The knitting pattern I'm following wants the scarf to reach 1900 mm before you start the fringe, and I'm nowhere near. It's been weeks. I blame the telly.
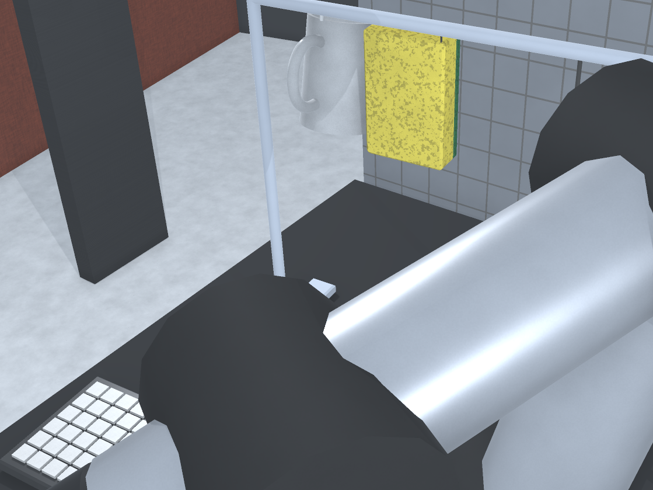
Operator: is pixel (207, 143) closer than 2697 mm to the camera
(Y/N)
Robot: N
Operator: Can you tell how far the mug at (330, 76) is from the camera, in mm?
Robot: 772 mm.
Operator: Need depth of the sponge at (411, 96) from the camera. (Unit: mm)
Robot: The camera is 745 mm from the sponge at (411, 96).
